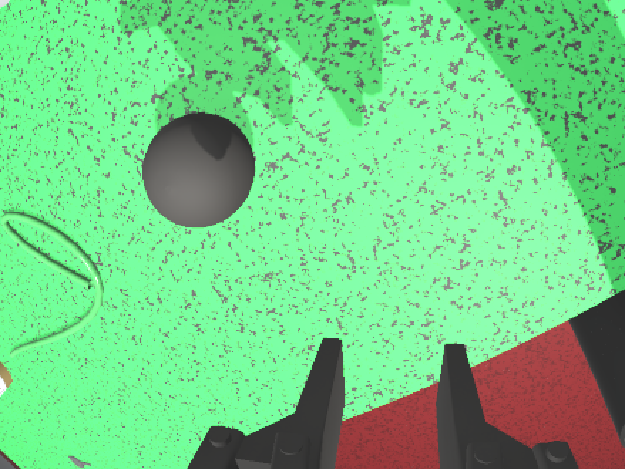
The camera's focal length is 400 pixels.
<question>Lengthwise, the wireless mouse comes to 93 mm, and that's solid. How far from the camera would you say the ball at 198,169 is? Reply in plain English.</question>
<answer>The distance between the lens and the ball at 198,169 is 168 mm.</answer>
